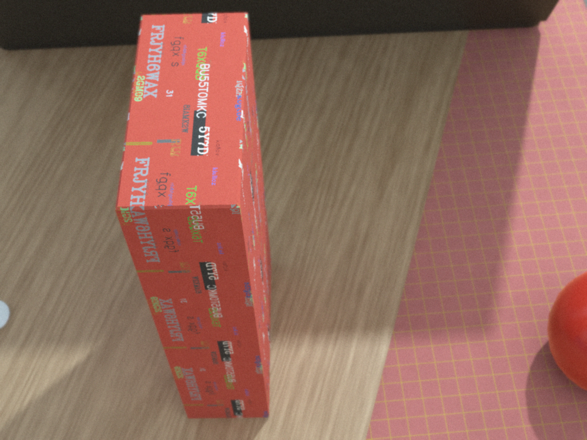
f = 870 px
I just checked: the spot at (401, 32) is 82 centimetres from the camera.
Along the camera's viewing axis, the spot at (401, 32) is 82 centimetres out.
